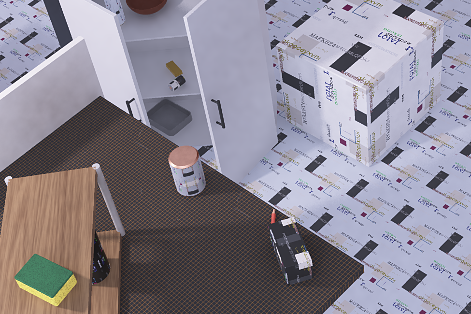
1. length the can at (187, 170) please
About 0.12 m, I think.
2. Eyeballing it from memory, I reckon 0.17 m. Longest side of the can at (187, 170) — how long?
My estimate is 0.12 m.
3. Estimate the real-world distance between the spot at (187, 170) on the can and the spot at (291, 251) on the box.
Approximately 0.33 m.
